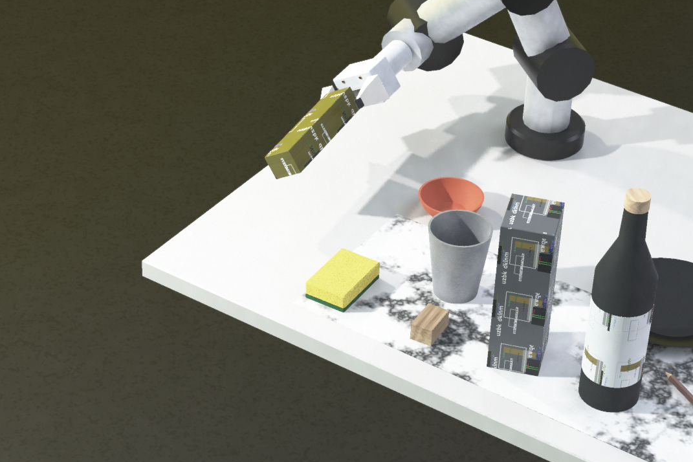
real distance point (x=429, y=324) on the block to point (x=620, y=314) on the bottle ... 0.9 feet
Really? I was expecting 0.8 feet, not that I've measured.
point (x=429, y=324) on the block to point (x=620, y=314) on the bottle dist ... 0.9 feet
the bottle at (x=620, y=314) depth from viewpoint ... 7.3 feet
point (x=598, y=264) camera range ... 7.3 feet
